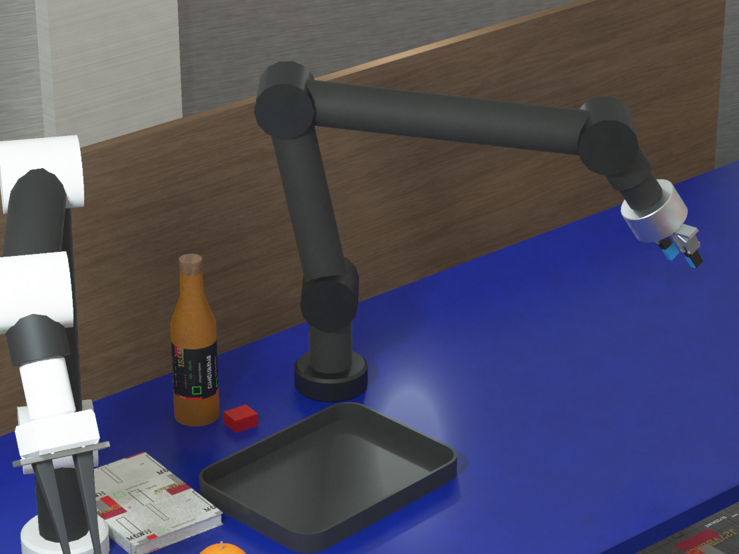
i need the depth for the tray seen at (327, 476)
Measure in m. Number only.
2.87
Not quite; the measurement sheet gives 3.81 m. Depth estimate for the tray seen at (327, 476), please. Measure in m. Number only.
3.81
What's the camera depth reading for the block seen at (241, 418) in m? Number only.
3.95
